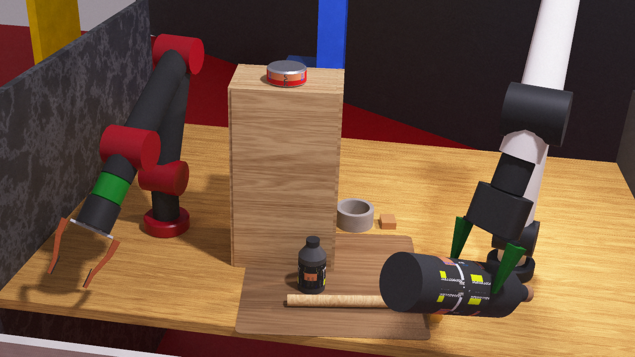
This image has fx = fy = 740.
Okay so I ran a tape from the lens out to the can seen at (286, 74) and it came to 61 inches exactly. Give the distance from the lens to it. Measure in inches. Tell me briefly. Relative to the camera, the can seen at (286, 74) sits at a depth of 61 inches.
